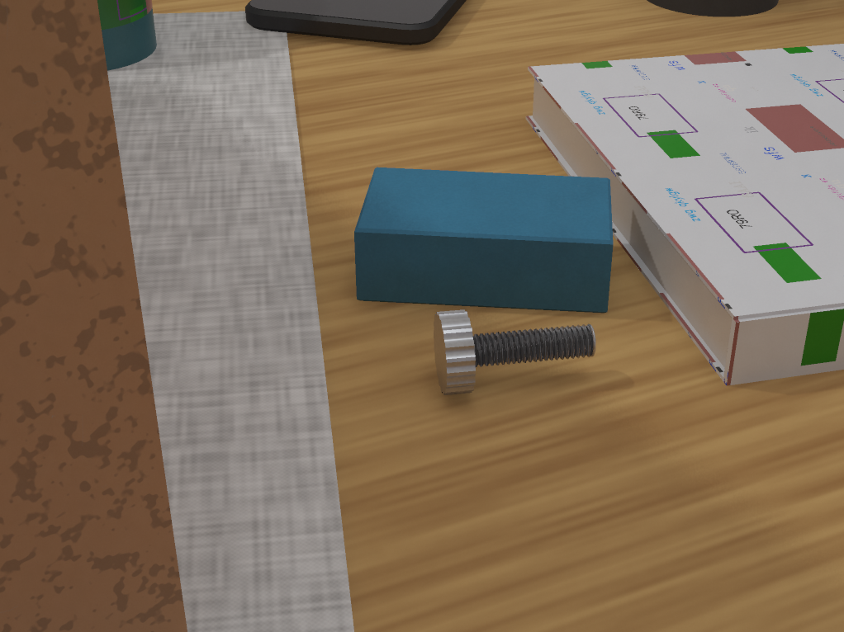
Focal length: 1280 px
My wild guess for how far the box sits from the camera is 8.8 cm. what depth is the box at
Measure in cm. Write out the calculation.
True size ≈ 6.4 cm
Opposite edges: (354, 233), (612, 245)
Size in the image = √((612 − 354)² + (245 − 233)²) = 258 px
Distance = focal length × true size ÷ size in the image = 1280 × 6.4 ÷ 258 = 31.8 cm
